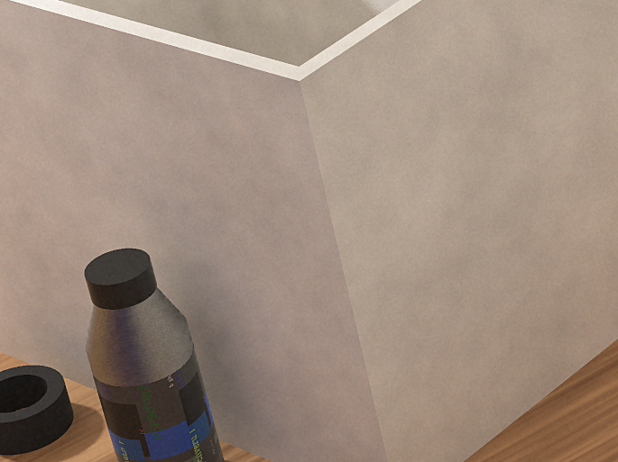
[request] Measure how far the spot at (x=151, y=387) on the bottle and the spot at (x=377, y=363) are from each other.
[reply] Around 11 cm.
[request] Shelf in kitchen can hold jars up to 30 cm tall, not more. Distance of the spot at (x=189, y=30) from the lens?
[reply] Around 159 cm.
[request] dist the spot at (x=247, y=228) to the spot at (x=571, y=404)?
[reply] Around 18 cm.
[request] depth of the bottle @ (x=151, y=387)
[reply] Around 134 cm.
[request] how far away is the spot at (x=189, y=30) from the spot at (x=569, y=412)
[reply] Around 33 cm.
